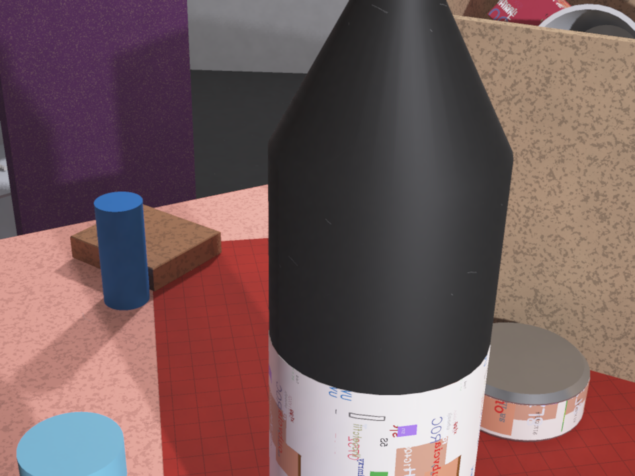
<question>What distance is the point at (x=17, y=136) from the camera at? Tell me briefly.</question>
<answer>Somewhere near 1715 mm.</answer>
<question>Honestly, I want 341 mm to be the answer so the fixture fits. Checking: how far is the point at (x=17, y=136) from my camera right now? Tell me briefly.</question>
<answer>Around 1715 mm.</answer>
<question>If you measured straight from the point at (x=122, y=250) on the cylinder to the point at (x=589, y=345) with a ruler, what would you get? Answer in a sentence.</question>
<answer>They're about 325 mm apart.</answer>
